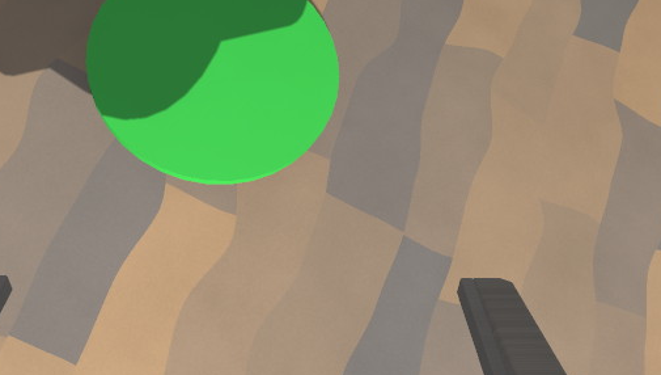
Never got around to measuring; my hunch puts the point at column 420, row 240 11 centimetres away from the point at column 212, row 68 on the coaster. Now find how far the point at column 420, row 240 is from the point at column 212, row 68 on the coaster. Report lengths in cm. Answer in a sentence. The segment joining the point at column 212, row 68 on the coaster and the point at column 420, row 240 has a length of 9.2 centimetres.
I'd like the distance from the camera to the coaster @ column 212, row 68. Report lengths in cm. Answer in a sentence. The coaster @ column 212, row 68 is at a depth of 18.9 centimetres.
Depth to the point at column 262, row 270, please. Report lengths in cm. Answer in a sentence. Relative to the camera, the point at column 262, row 270 sits at a depth of 17.9 centimetres.
